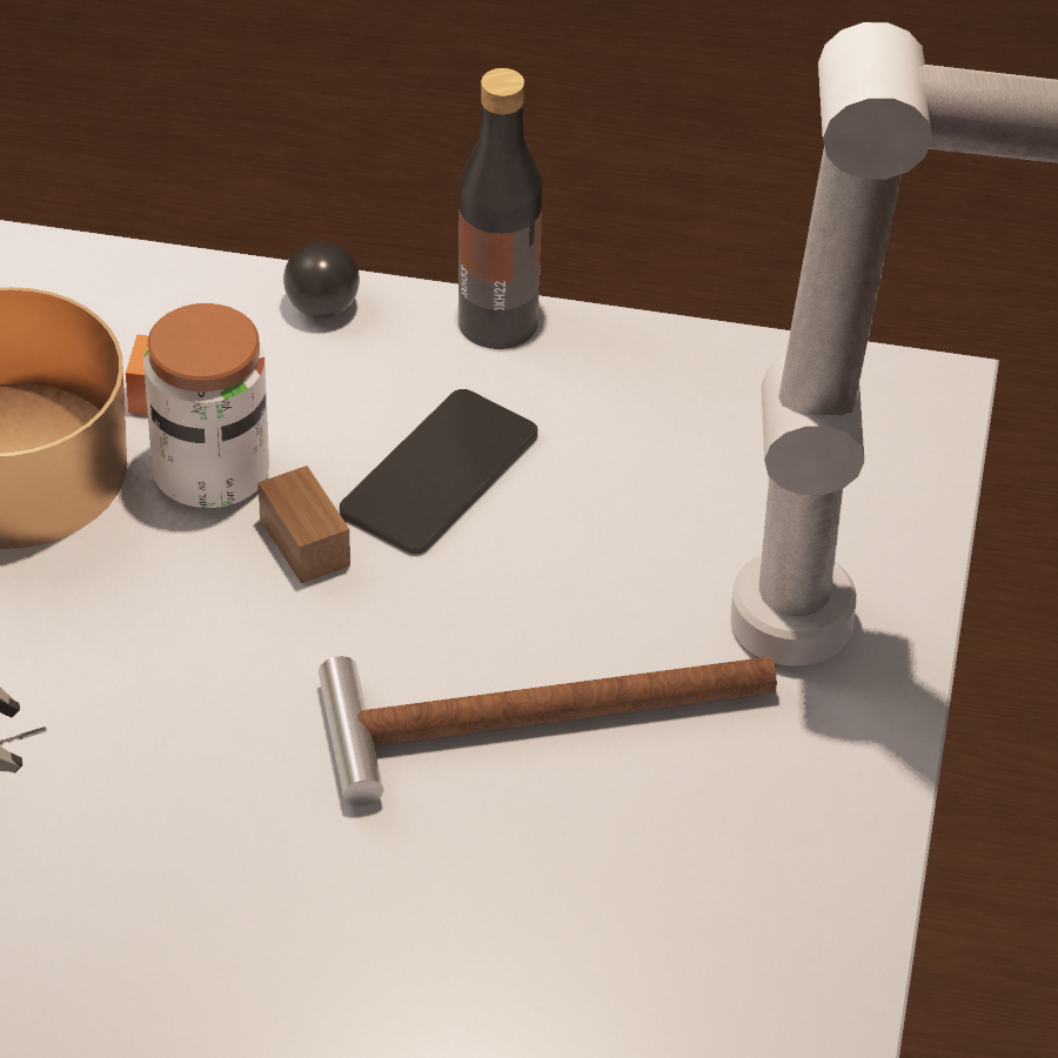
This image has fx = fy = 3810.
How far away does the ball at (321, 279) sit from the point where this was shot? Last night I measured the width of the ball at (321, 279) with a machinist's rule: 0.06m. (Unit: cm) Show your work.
Physical size = 6.0 cm (your figure)
Edge pixels: (294, 253), (347, 306)
Apparent size = √((347 − 294)² + (306 − 253)²) = 75 px
Depth = focal length × physical size / apparent size = 3810 × 6.0 / 75 = 304.8 cm
